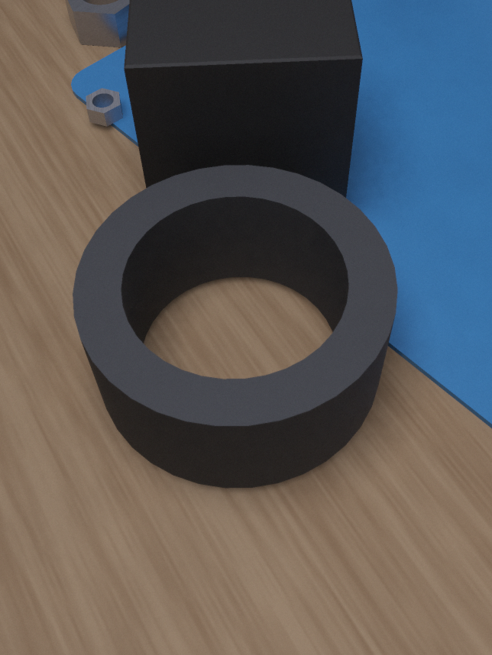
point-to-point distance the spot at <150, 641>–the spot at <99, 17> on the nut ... 0.302m
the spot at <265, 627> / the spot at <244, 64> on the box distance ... 0.185m
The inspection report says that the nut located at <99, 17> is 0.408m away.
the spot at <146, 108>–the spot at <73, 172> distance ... 0.096m
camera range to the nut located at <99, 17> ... 0.408m
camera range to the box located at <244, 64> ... 0.271m
